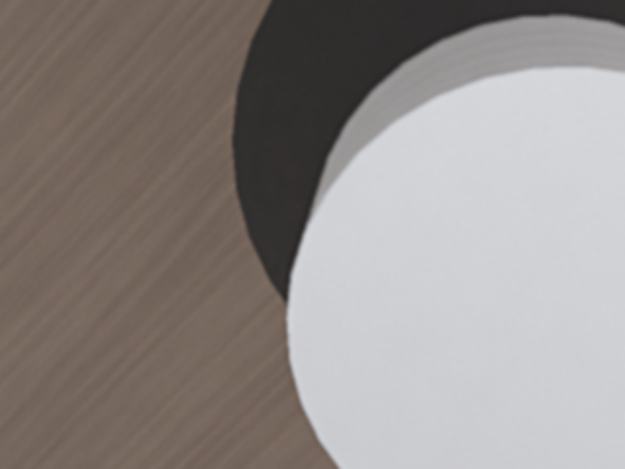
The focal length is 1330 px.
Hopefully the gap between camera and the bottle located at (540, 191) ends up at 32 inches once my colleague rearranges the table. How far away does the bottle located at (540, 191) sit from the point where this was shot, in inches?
3
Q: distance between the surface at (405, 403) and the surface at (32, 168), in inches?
5
